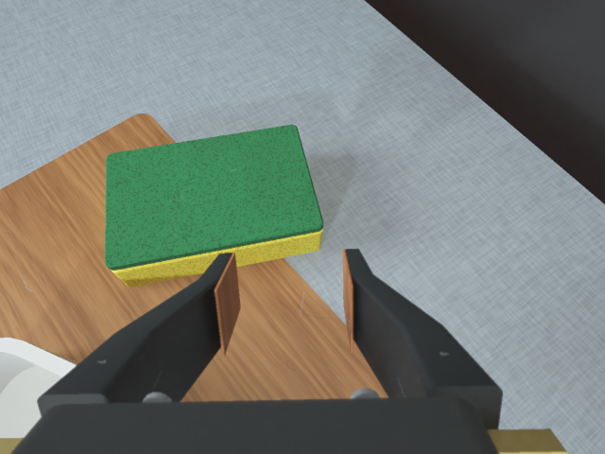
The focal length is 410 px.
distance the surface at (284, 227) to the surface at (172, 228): 5.7cm
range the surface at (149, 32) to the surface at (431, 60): 22.6cm
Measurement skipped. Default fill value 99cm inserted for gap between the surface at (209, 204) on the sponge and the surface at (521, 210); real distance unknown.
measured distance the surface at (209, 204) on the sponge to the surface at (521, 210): 18.9cm
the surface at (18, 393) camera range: 19.7cm
